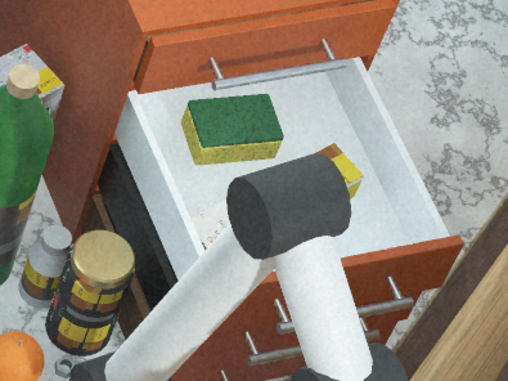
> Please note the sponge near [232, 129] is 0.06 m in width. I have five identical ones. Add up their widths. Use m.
That would be 0.3 m.
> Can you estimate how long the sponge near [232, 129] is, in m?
0.09 m end to end.
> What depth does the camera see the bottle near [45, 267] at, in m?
That's 2.45 m.
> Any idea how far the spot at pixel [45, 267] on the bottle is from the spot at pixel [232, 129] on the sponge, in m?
It comes to 0.21 m.
